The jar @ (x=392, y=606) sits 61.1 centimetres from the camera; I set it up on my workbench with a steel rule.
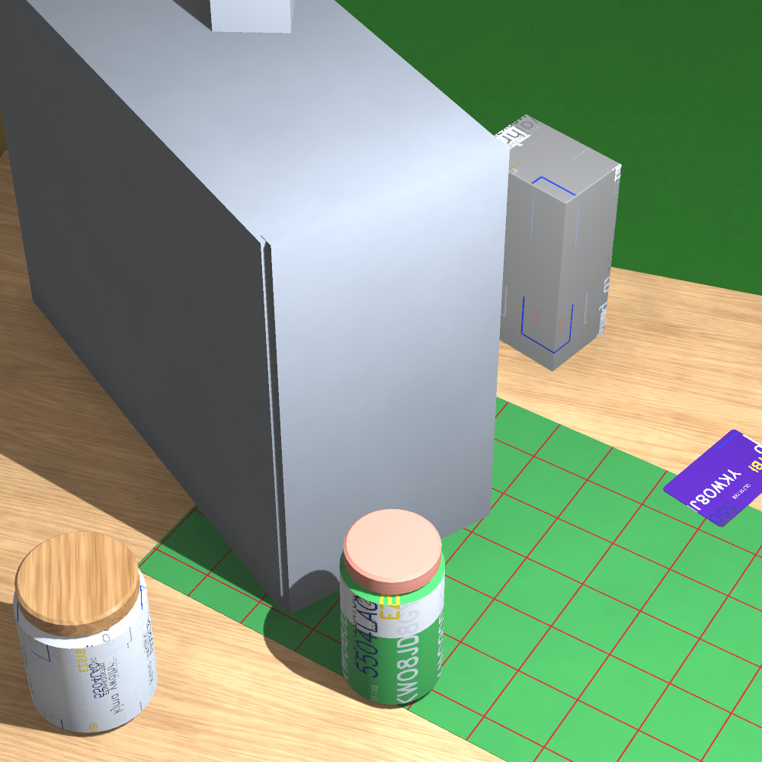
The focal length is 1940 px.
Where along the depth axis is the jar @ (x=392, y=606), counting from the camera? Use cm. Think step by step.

Depth = 61.1 cm (given)
No estimate is needed, so the answer is 61.1 cm.
